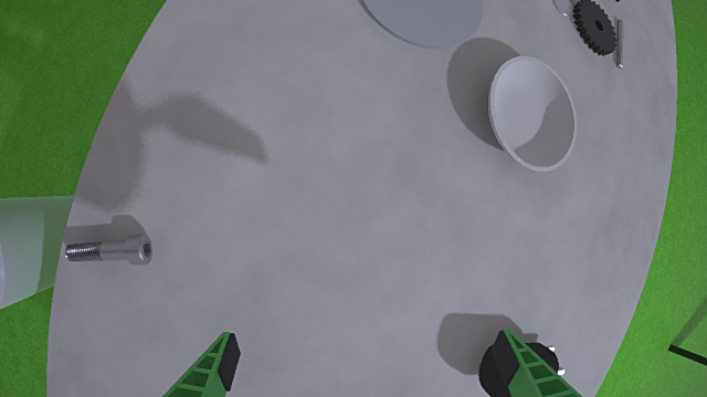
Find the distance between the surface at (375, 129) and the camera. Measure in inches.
7.9 inches
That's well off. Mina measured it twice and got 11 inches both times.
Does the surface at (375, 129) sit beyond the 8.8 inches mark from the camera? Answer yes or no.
yes
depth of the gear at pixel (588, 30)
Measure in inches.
12.2 inches
